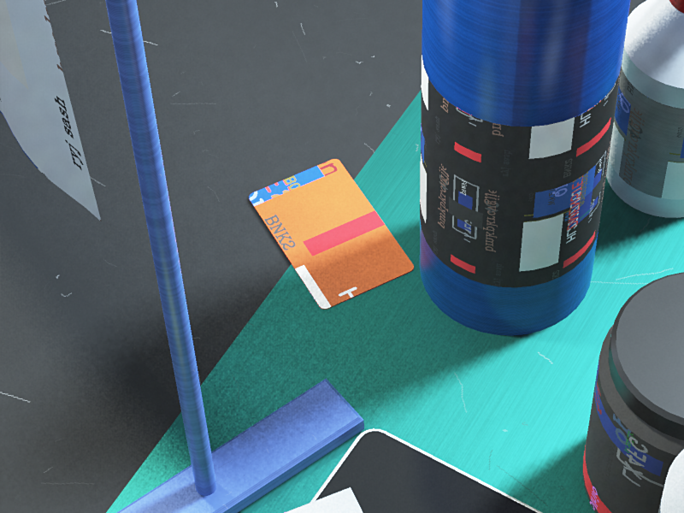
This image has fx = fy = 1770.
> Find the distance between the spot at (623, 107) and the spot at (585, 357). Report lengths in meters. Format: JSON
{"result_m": 0.127}
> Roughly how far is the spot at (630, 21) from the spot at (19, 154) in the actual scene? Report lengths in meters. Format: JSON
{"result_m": 0.336}
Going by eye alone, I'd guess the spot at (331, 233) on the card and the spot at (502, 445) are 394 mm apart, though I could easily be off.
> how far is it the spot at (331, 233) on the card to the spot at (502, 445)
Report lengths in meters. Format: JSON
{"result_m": 0.153}
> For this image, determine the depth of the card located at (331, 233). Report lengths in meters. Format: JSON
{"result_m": 0.916}
